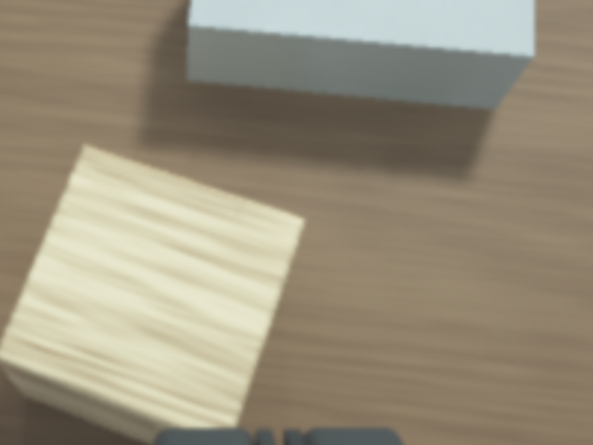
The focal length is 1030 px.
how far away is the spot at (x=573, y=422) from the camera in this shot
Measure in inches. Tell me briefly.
I'd estimate 10.7 in.
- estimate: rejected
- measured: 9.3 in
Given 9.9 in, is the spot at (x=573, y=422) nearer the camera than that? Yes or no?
yes
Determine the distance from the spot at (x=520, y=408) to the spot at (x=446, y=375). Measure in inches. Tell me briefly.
It comes to 0.6 in.
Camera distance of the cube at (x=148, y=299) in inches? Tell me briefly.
The camera is 7.4 in from the cube at (x=148, y=299).
